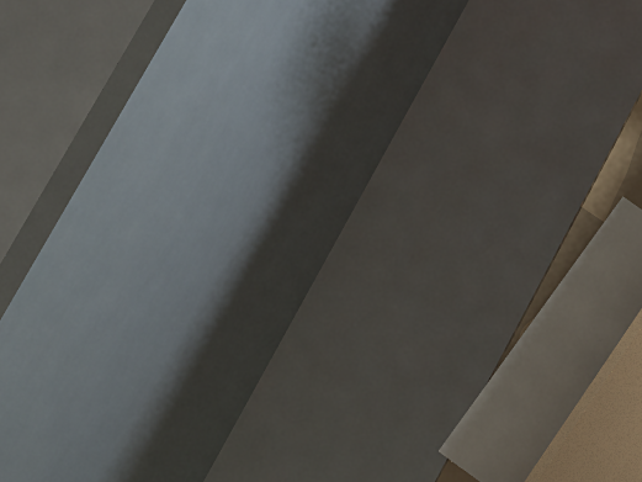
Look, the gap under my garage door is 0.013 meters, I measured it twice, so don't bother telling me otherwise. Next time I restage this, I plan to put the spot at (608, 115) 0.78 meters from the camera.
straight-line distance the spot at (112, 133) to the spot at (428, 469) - 1.18 meters
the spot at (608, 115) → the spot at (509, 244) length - 0.22 meters
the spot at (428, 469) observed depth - 2.4 meters
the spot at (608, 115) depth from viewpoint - 2.46 meters
